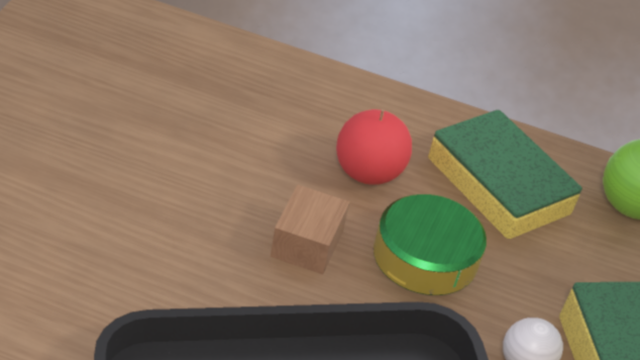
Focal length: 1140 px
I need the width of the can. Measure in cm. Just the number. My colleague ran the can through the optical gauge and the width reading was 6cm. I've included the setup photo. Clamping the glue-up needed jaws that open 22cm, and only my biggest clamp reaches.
6

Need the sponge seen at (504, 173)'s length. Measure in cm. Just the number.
8.5

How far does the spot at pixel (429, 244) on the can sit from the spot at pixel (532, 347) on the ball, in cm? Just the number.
8.4

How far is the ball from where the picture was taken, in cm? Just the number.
58.9

